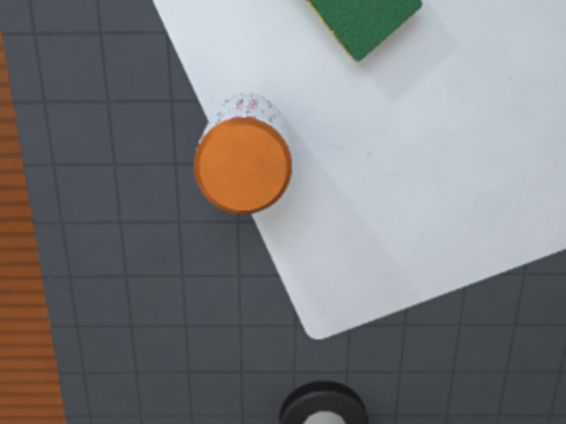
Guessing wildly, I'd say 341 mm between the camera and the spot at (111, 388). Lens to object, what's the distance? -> 610 mm
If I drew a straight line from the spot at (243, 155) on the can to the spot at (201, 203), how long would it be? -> 148 mm
